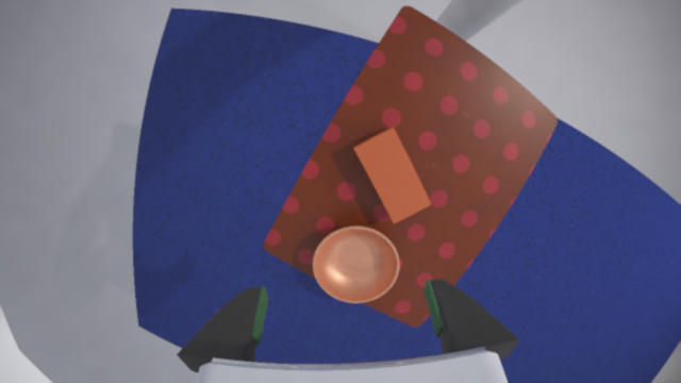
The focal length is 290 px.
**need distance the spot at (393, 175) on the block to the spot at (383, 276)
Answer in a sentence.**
The 3D distance between the spot at (393, 175) on the block and the spot at (383, 276) comes to 14.1 centimeters.

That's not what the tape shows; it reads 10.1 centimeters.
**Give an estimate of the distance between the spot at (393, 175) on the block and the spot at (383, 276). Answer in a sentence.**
Measured point to point, the spot at (393, 175) on the block and the spot at (383, 276) are 10.1 centimeters apart.

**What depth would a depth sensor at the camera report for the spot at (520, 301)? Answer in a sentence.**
The distance between the lens and the spot at (520, 301) is 28.7 centimeters.

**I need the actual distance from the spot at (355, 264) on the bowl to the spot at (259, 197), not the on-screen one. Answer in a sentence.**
The spot at (355, 264) on the bowl and the spot at (259, 197) are 11.4 centimeters apart.

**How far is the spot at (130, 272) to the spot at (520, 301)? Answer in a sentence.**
From the spot at (130, 272) to the spot at (520, 301) it is 144.3 centimeters.

